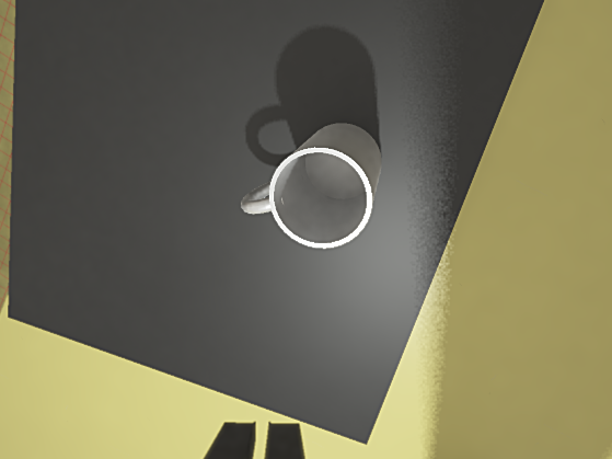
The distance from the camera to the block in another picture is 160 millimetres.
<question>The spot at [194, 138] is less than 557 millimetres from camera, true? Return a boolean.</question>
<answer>true</answer>
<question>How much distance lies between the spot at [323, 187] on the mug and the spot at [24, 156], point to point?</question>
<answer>~296 millimetres</answer>
